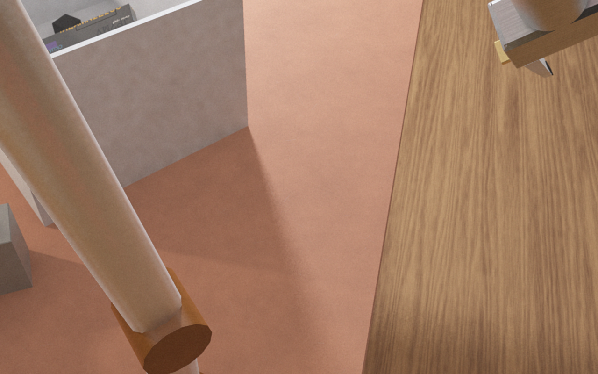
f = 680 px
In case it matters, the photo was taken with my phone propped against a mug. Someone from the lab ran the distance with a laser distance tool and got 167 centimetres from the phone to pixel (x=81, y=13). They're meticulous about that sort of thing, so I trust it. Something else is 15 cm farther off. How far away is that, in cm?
Going by the figure you gave, it's 182 cm.
